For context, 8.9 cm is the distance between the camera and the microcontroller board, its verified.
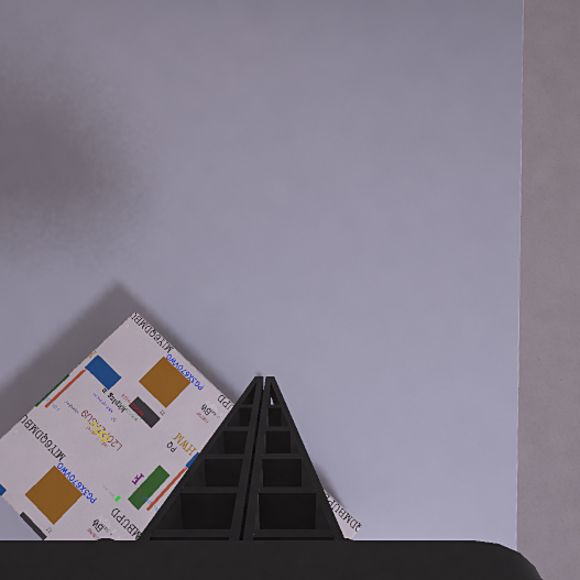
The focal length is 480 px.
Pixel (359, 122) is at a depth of 39.3 cm.
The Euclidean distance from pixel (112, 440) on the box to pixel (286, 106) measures 28 cm.
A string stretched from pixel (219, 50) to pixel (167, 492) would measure 33.9 cm.
